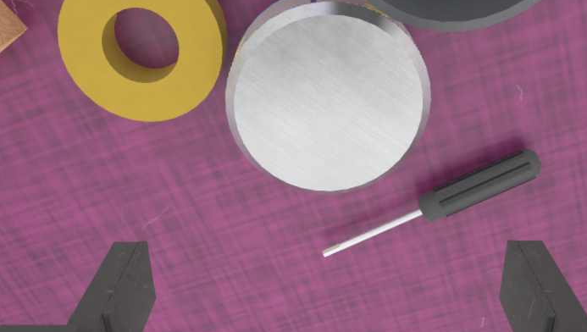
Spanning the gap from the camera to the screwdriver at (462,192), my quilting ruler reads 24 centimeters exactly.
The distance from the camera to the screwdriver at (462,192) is 24 centimeters.
